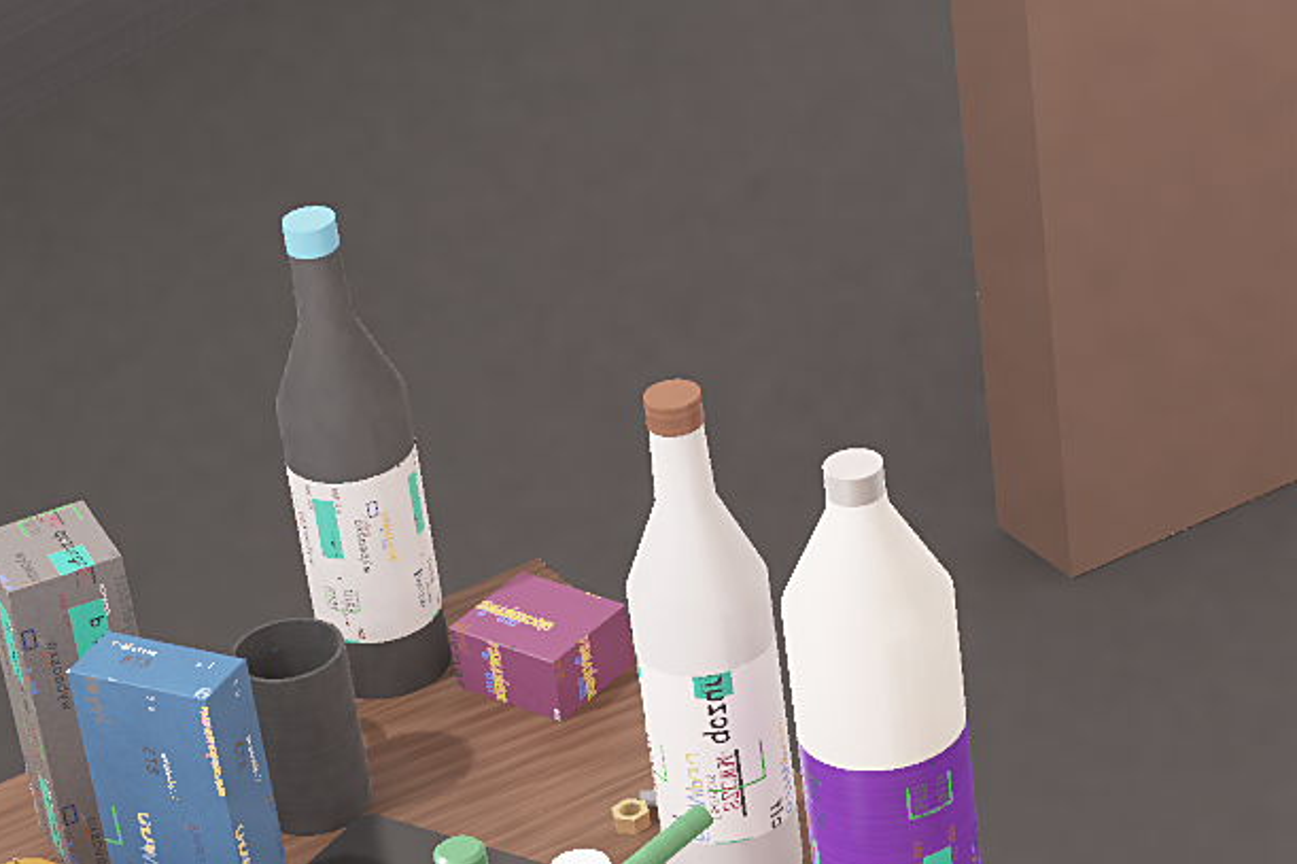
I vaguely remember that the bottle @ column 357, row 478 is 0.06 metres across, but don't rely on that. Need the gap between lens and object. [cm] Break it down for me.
Physical span ≈ 7.3 cm
Edges: (288, 464), (413, 440)
Apparent span = √((413 − 288)² + (464 − 440)²) = 127 px
Focal length ≈ 4880 px
Depth = focal length × physical span / apparent span = 4880 × 7.3 / 127 = 280.5 cm
